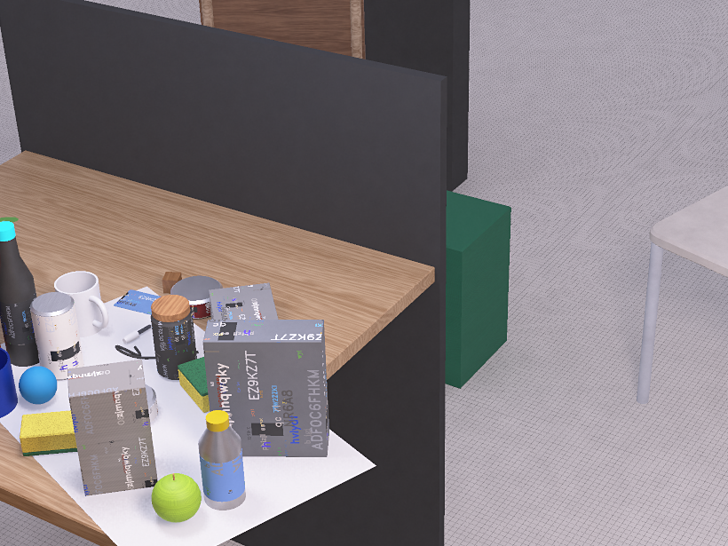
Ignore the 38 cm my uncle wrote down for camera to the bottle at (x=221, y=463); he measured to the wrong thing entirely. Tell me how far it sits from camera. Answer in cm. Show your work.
True size ≈ 5.6 cm
Opposite edges: (199, 462), (242, 458)
Size in the image = √((242 − 199)² + (462 − 458)²) = 43 px
Focal length ≈ 1480 px
Distance = focal length × true size ÷ size in the image = 1480 × 5.6 ÷ 43 = 192.7 cm
